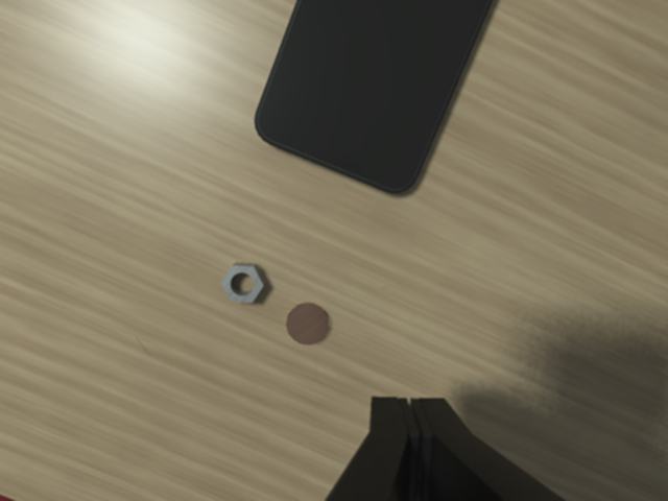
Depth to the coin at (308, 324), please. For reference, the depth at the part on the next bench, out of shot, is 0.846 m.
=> 0.221 m
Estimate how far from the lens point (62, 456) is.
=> 0.232 m
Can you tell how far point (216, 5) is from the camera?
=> 0.202 m
